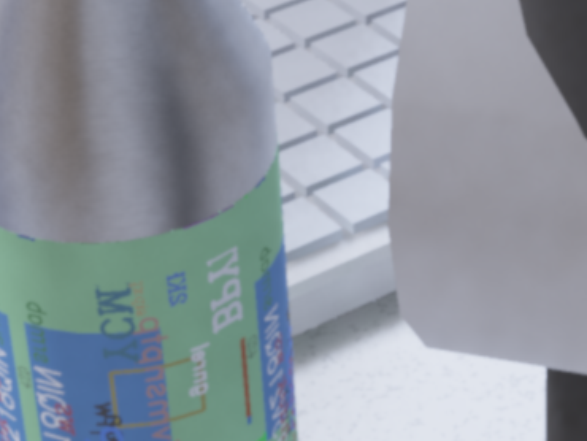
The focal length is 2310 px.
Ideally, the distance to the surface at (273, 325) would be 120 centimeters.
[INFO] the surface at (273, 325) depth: 40.7 centimeters.
